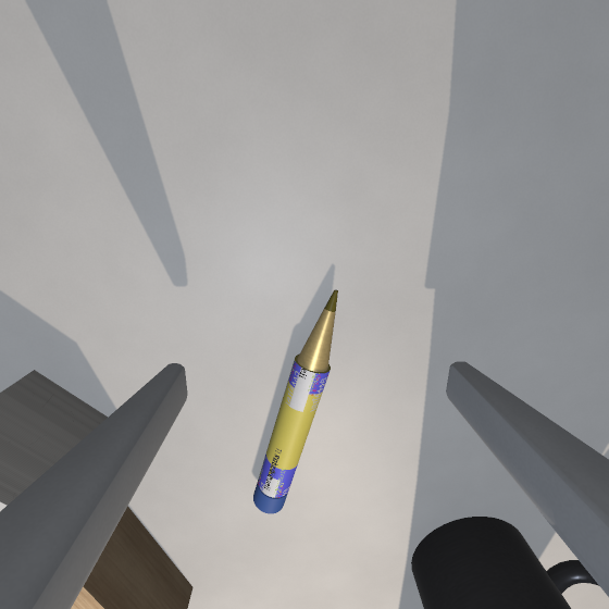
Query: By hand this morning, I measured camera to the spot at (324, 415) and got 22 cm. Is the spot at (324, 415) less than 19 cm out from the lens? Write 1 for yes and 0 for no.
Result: 0
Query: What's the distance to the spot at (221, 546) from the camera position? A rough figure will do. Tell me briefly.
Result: 26 cm from the camera.
